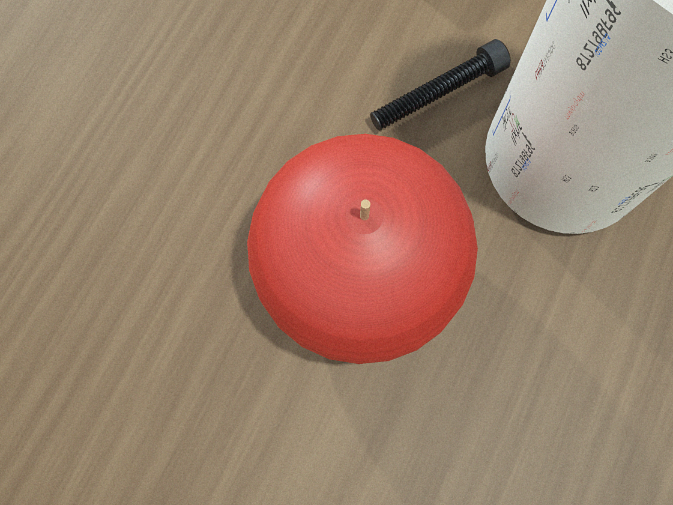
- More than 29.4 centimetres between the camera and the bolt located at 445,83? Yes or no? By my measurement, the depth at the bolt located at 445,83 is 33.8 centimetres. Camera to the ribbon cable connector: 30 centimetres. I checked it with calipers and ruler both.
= yes
